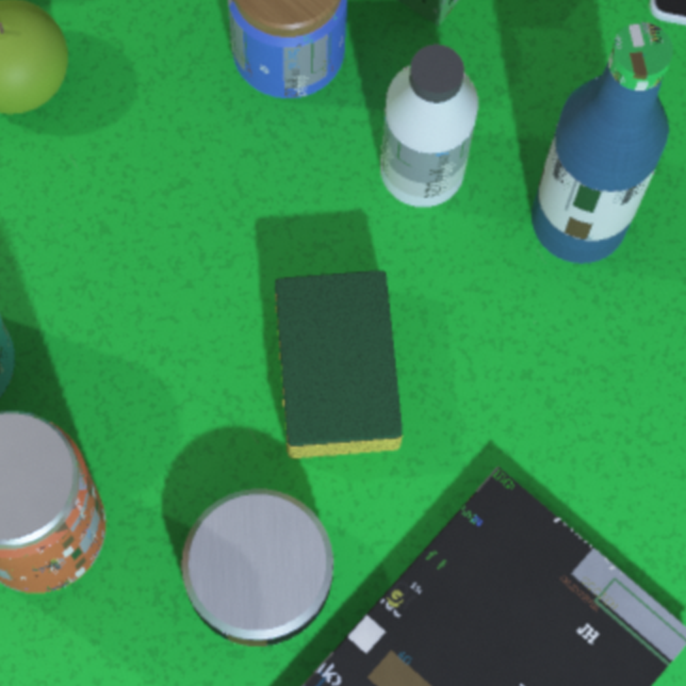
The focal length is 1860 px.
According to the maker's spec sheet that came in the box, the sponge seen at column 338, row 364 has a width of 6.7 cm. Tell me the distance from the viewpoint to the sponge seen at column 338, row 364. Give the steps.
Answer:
Actual size = 6.7 cm (given)
Edges: (281, 368), (395, 359)
Size in pixels = sqrt((395 - 281)^2 + (368 - 359)^2) = 114 px
Depth = focal length * actual size / size in pixels = 1860 * 6.7 / 114 = 109.3 cm
